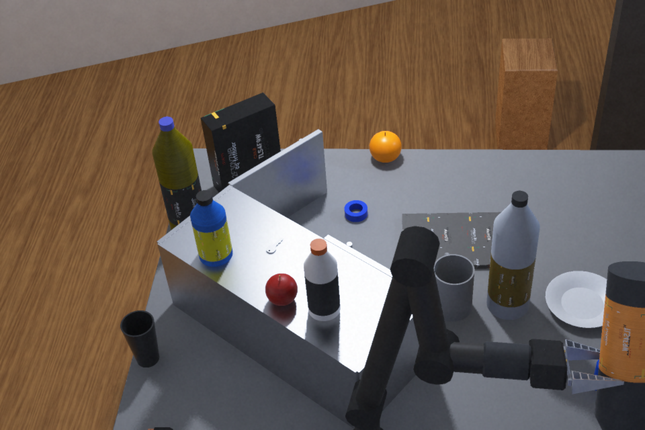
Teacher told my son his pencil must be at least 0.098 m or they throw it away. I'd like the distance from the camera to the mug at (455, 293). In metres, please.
The mug at (455, 293) sits about 1.91 m away.

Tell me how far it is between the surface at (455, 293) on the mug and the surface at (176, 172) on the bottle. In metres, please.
Somewhere around 0.65 m.

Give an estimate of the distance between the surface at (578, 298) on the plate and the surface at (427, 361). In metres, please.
I'd say 0.69 m.

